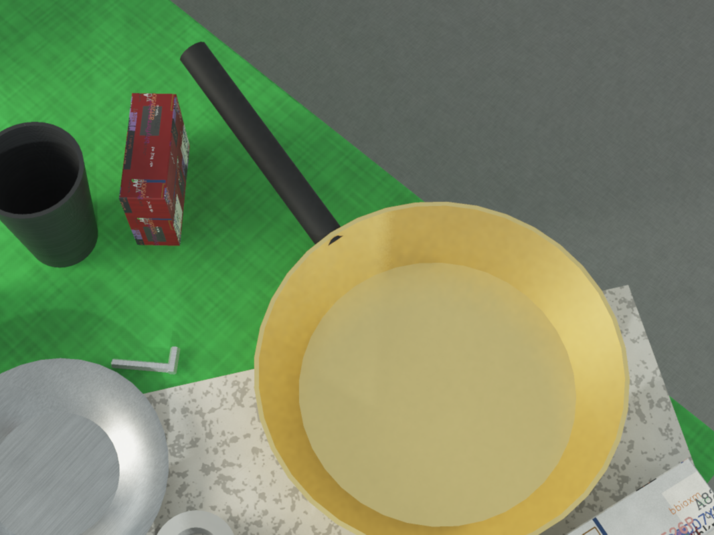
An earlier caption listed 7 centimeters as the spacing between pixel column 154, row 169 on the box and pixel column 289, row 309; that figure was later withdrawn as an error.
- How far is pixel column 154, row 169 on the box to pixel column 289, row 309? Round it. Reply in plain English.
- Just about 13 centimeters.
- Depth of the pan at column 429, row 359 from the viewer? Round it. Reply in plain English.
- It's roughly 80 centimeters from the lens.
